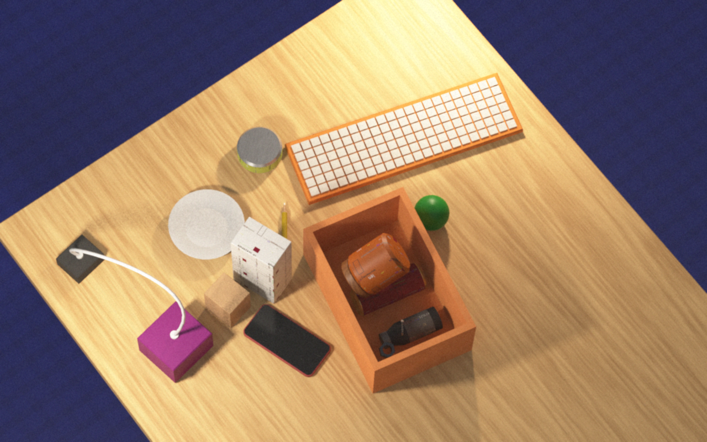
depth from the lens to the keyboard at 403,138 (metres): 4.37
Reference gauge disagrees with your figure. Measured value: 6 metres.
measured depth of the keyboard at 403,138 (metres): 6
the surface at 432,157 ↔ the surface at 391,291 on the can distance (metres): 0.41
